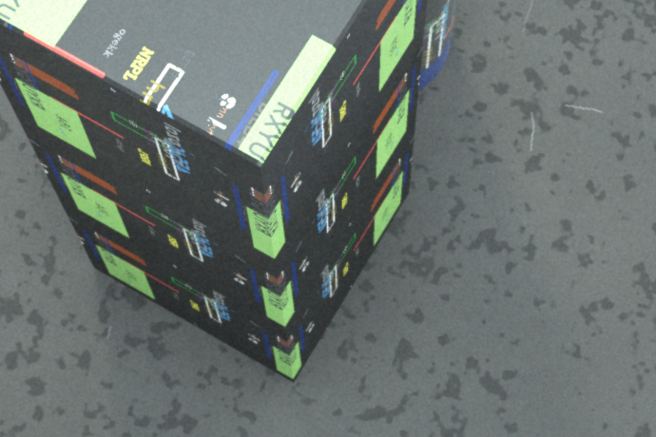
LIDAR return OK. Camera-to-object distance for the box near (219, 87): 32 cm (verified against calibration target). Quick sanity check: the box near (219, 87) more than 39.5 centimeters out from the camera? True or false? false
